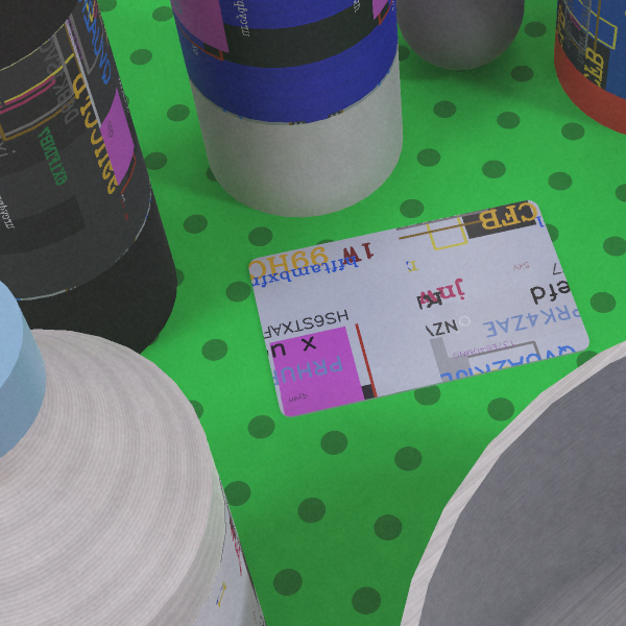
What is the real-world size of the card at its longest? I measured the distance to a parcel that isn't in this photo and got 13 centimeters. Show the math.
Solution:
Distance ~ 38.4 cm
Edges: (265, 340), (562, 272)
Span in the image = sqrt((562 - 265)**2 + (340 - 272)**2) = 305 px
Focal length ~ 1380 px
Physical span = distance * span in the image / focal length = 38.4 * 305 / 1380 = 8.5 cm
